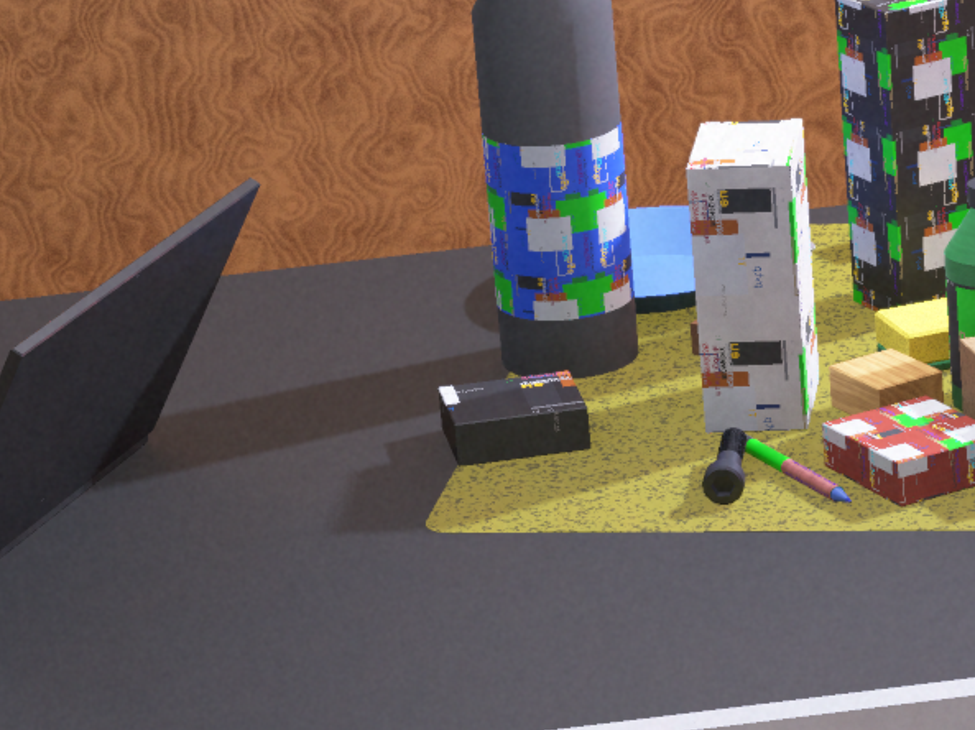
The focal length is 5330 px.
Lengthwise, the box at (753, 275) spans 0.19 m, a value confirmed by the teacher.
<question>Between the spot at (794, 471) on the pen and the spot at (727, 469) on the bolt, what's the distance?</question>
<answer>Around 0.05 m.</answer>
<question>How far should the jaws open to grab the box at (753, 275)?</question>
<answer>Around 0.07 m.</answer>
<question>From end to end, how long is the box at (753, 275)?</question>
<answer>0.19 m.</answer>
